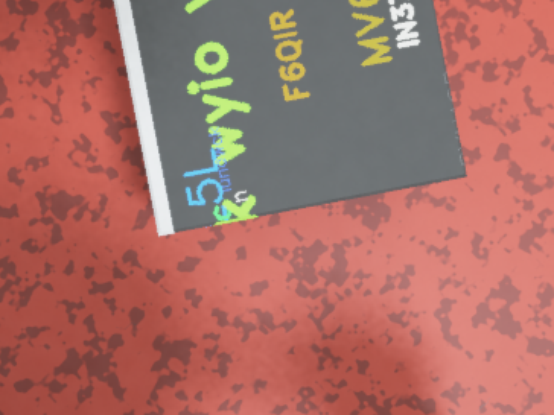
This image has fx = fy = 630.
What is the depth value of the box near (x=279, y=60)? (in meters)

0.144

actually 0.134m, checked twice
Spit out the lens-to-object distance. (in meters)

0.134

